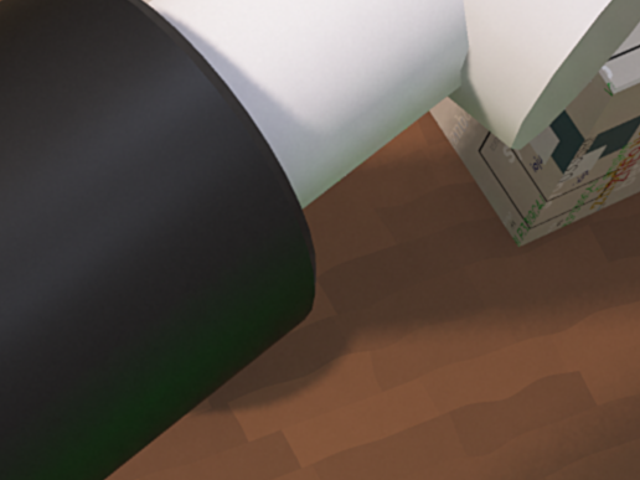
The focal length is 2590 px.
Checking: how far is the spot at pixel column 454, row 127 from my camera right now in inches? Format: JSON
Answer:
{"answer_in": 26.6}
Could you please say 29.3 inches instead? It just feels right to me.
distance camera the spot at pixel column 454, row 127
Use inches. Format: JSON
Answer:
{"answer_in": 26.6}
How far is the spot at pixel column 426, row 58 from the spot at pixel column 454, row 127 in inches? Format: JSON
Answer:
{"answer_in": 9.5}
